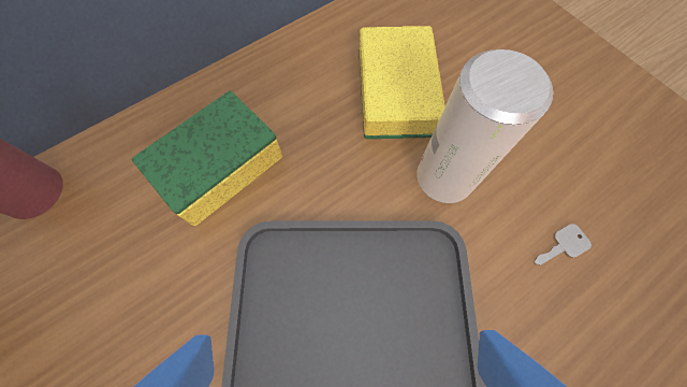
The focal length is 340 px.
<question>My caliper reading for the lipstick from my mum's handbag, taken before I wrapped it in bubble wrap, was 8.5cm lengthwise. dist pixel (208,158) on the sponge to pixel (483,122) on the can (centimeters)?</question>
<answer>It's about 21cm.</answer>
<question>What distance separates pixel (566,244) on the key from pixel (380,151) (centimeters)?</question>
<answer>Estimated: 18cm.</answer>
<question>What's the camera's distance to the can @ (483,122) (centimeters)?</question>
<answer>Looks like 19.3cm.</answer>
